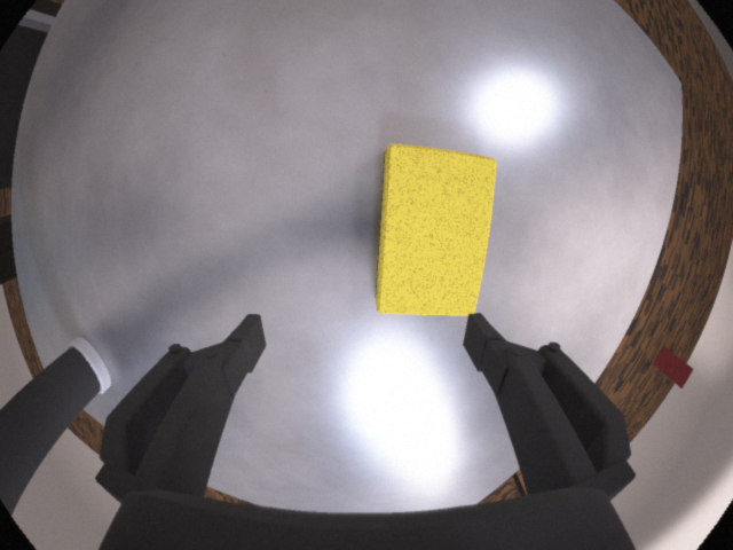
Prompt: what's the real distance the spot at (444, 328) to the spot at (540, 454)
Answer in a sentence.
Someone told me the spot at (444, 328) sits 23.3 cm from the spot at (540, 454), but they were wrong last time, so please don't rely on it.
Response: The vector from the spot at (444, 328) to the spot at (540, 454) has a length of 16.9 cm.

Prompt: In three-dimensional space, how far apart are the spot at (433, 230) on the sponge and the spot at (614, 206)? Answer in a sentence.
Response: From the spot at (433, 230) on the sponge to the spot at (614, 206) it is 20.4 cm.

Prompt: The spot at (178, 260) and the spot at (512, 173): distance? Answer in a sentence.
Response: Between the spot at (178, 260) and the spot at (512, 173), the distance is 27.5 cm.

